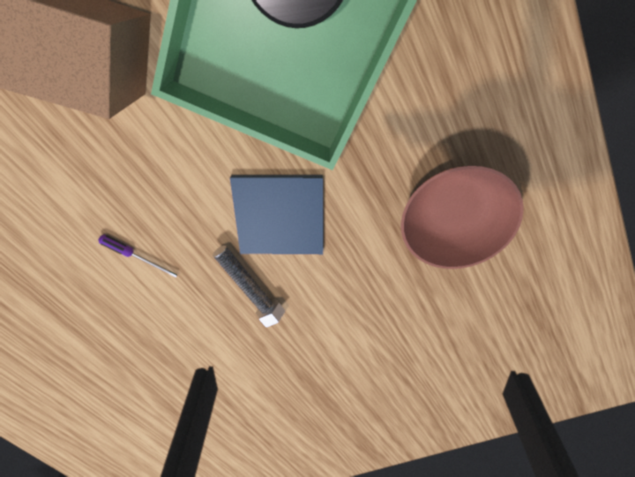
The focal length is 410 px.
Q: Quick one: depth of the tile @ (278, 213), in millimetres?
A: 453
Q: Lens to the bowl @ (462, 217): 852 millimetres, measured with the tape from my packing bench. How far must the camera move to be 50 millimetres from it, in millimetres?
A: 802
